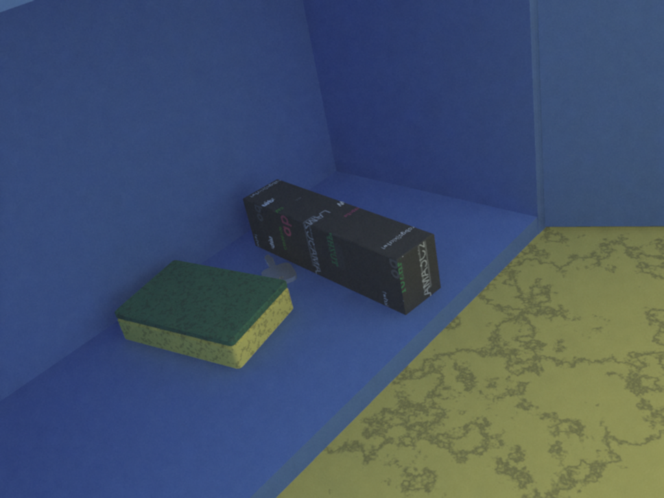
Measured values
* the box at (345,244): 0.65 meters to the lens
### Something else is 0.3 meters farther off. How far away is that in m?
0.95

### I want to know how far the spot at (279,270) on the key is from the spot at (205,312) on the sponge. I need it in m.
0.109

